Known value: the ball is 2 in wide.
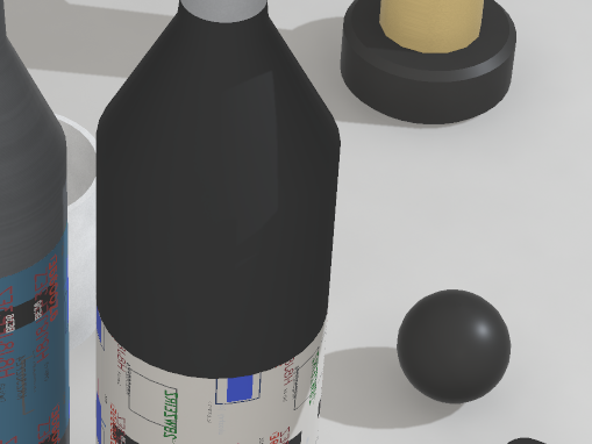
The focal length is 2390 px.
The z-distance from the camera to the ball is 42.3 in.
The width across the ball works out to 2 in.
